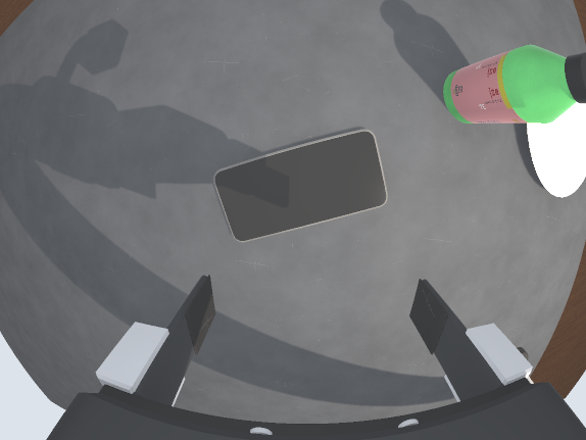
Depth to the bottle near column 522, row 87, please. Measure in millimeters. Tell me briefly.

About 99 mm from the camera.

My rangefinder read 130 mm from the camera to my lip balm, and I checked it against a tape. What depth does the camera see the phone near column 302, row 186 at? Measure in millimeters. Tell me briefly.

I'd estimate 226 mm.

